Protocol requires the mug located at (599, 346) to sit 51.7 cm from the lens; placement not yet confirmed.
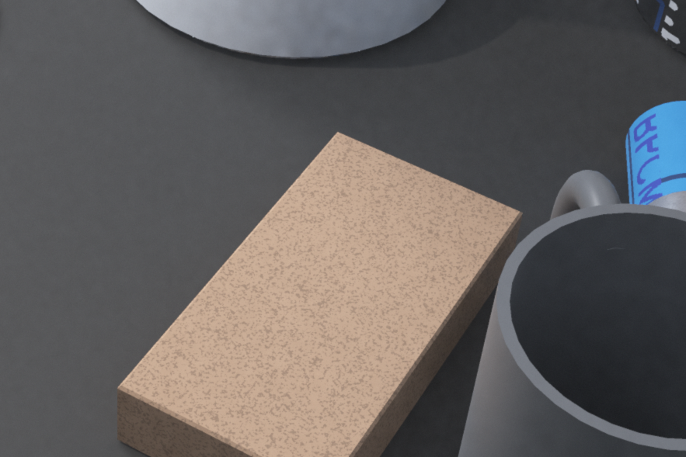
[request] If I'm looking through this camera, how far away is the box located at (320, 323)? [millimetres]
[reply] 447 millimetres
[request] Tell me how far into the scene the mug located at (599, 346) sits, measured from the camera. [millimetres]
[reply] 434 millimetres
